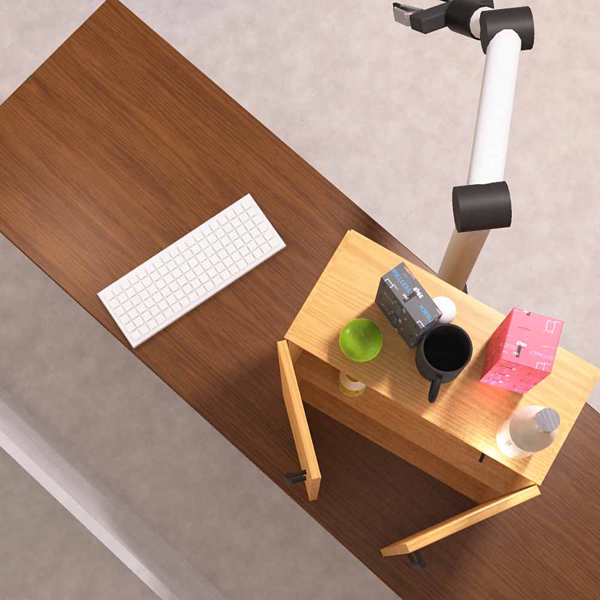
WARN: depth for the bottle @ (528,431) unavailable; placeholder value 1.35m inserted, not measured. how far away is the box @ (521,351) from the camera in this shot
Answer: 1.61m
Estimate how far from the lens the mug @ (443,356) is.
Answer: 1.8m
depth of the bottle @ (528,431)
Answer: 1.61m
